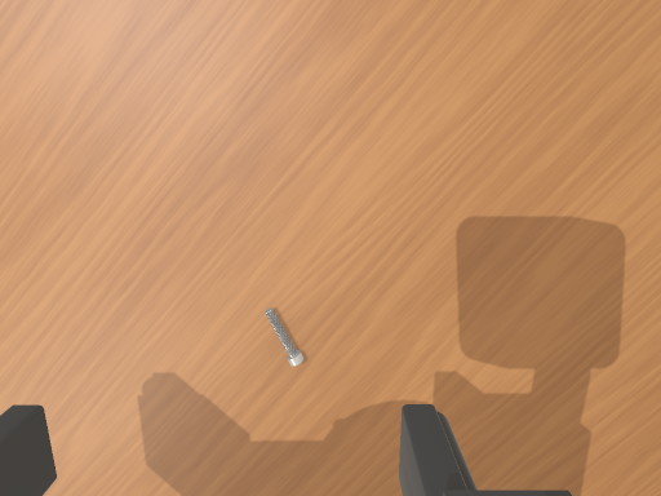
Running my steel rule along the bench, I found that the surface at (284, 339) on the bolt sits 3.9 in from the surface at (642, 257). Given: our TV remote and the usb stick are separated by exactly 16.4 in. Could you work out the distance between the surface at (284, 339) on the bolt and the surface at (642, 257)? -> 3.9 in
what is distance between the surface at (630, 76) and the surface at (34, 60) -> 5.6 in
